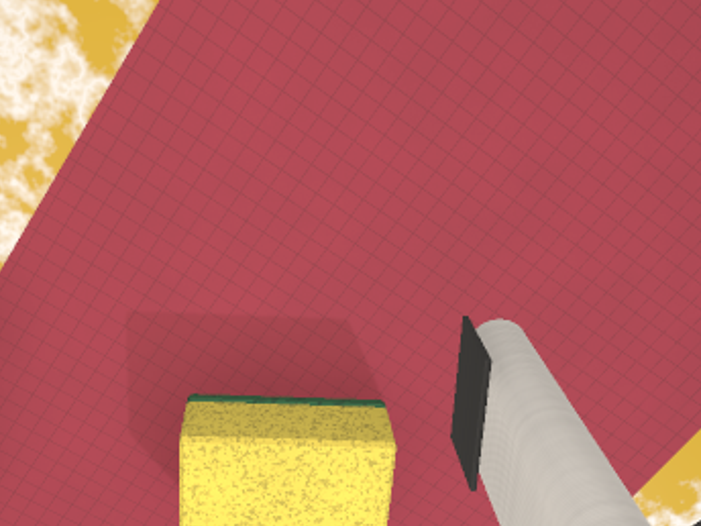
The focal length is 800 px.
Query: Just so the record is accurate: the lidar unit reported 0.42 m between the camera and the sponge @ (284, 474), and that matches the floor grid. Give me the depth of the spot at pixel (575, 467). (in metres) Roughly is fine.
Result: 0.11 m
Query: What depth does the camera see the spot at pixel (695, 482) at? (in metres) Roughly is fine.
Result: 0.5 m
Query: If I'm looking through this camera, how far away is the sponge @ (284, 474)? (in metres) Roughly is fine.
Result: 0.42 m
